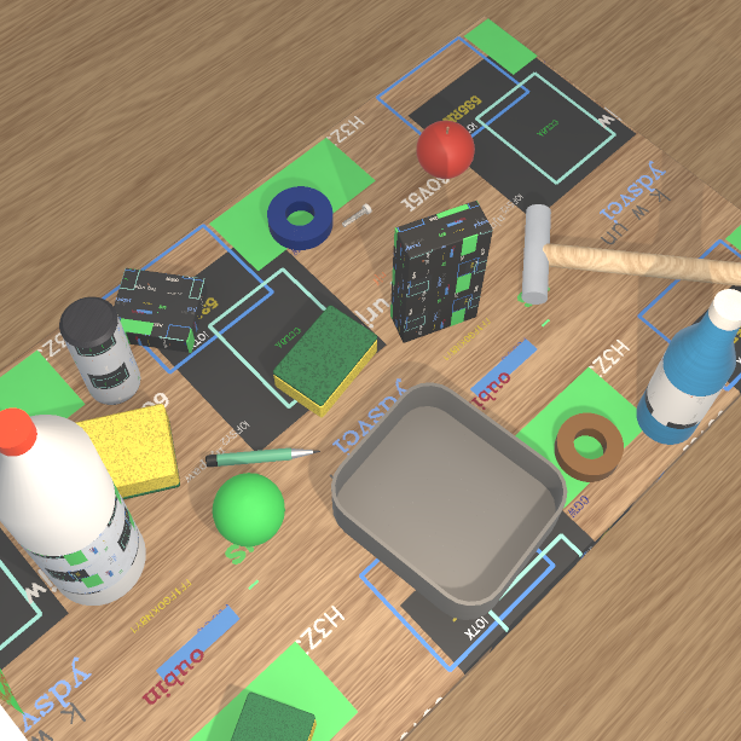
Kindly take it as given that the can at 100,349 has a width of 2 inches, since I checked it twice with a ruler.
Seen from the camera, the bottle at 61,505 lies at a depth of 32.3 inches.
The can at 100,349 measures 2 inches across.
